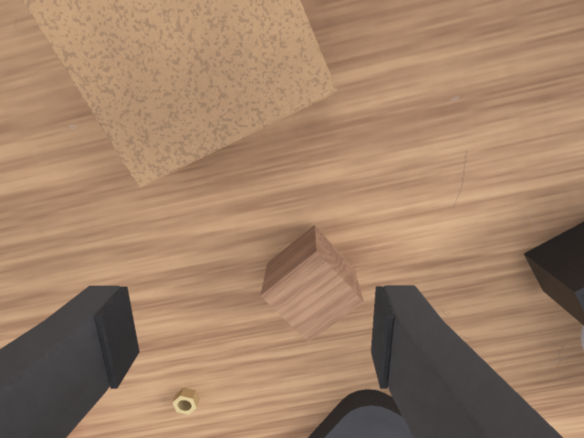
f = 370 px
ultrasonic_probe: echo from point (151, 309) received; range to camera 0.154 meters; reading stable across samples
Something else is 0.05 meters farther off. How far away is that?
0.204 meters
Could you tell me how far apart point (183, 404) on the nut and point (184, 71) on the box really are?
0.143 meters
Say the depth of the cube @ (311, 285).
0.12 meters
